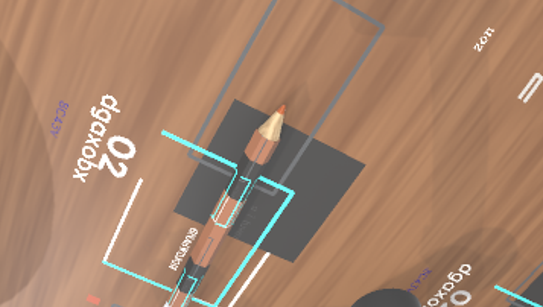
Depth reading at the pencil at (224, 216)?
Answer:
189 millimetres
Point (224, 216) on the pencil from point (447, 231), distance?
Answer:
91 millimetres
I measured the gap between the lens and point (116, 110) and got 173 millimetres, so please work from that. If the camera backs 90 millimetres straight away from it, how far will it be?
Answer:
263 millimetres
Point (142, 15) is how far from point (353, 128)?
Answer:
79 millimetres
